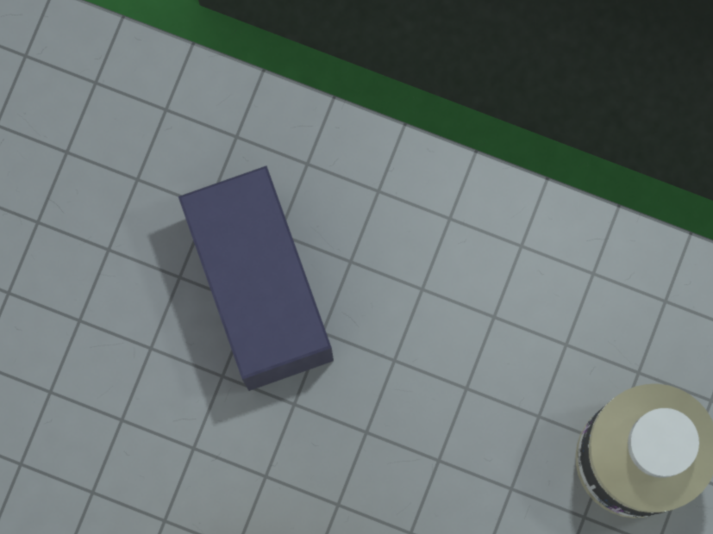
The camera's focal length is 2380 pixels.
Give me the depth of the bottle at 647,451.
around 1.045 meters
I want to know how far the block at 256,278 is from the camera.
around 1.114 meters
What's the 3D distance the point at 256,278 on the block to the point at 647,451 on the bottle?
around 0.203 meters
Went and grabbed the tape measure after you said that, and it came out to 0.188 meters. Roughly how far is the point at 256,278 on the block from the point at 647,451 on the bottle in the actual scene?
0.188 meters
